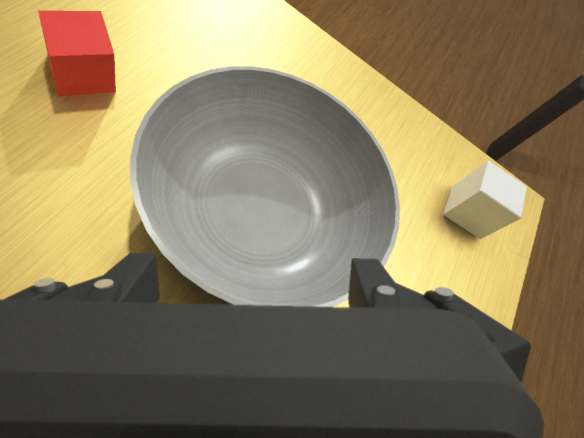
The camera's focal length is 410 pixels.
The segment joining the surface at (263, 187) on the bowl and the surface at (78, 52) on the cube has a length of 13.5 cm.
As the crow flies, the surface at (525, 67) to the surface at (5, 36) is 226.5 cm.
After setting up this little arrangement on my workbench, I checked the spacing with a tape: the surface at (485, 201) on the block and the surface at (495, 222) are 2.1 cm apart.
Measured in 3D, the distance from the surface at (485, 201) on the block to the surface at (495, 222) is 2.1 cm.
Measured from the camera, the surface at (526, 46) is 192.7 cm away.
